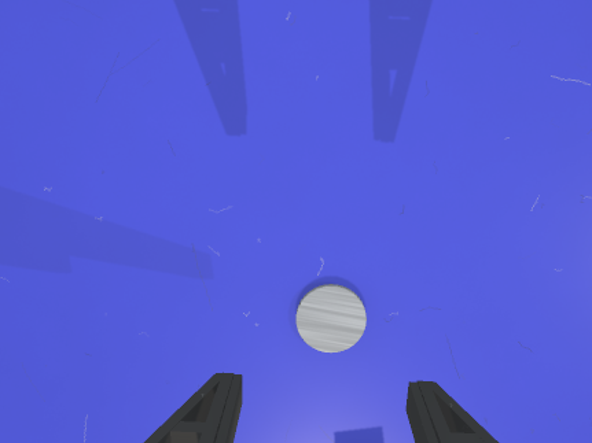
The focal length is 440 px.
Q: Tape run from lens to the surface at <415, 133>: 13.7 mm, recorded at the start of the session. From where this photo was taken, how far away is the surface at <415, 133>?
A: About 13.7 cm, going by the photo. Is 13.7 mm a typo?
